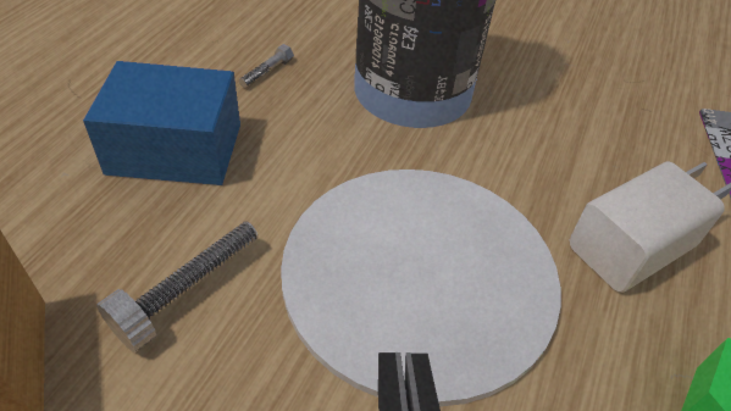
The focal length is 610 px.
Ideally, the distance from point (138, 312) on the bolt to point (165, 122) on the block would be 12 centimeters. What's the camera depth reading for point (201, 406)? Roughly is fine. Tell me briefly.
I'd estimate 18 centimeters.
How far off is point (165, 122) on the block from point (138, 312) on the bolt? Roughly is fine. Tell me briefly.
7 centimeters
